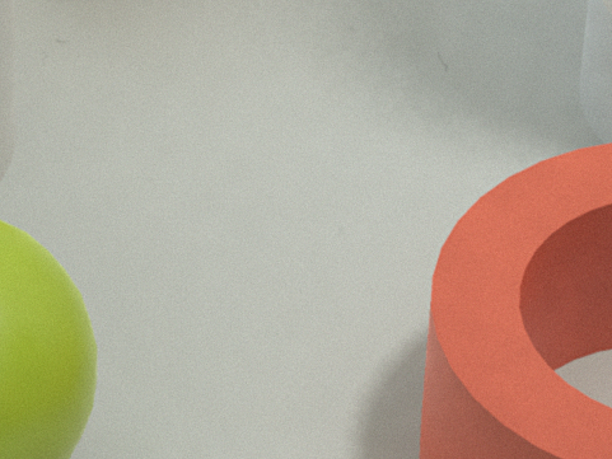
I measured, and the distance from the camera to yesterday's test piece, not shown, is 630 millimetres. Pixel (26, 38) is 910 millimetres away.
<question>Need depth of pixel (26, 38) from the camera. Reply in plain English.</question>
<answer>910 millimetres from the camera.</answer>
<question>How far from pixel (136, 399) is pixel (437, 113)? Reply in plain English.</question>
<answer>106 millimetres</answer>
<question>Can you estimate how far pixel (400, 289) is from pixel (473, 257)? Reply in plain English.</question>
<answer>It comes to 53 millimetres.</answer>
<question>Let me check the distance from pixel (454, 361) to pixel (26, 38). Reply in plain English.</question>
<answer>Straight line: 166 millimetres.</answer>
